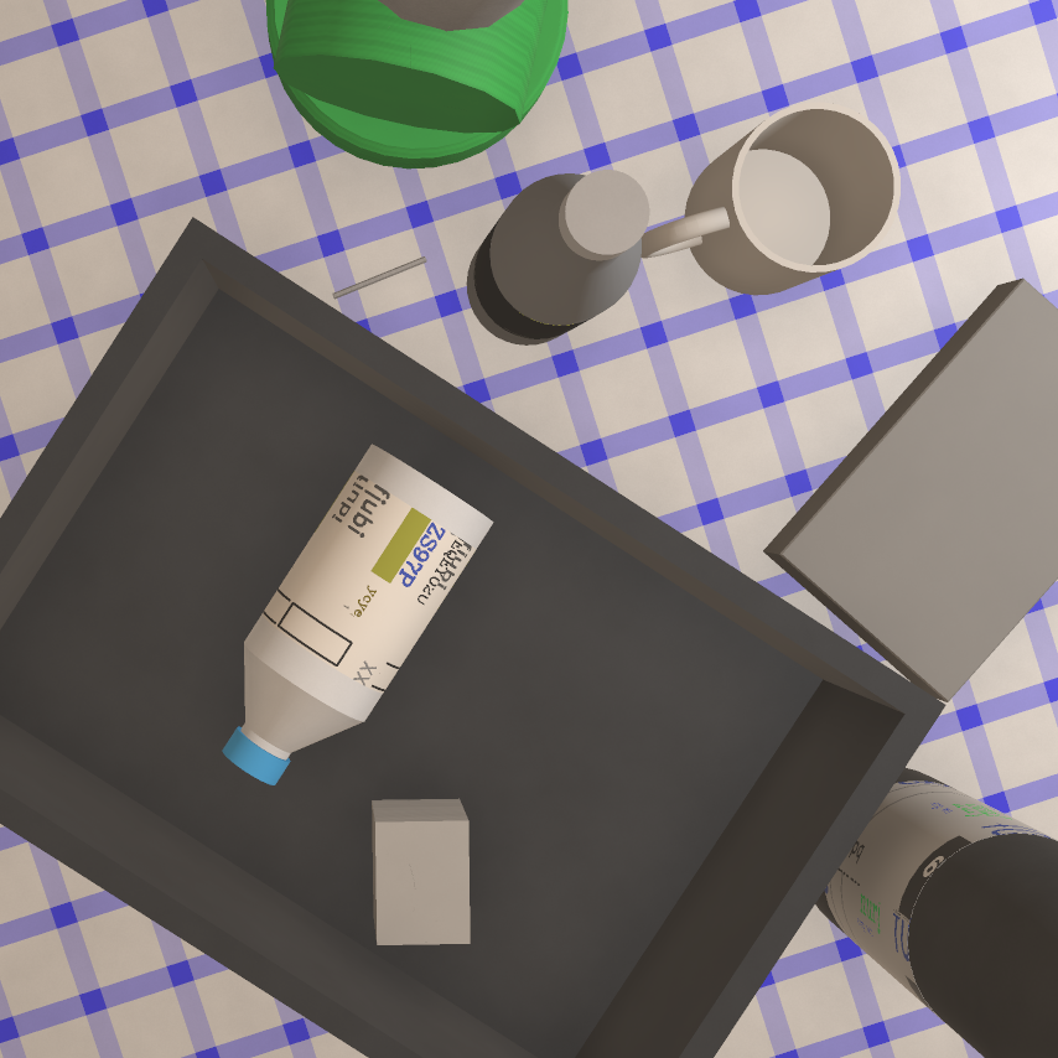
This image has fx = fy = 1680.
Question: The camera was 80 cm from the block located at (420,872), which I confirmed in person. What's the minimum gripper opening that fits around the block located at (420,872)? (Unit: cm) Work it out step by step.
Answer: Depth = 80.0 cm, as given
Endpoints: (374, 872), (469, 871)
Apparent span = sqrt((469 - 374)^2 + (872 - 871)^2) = 95 px
Actual span = depth * apparent span / focal length = 80.0 * 95 / 1680 = 4.5 cm
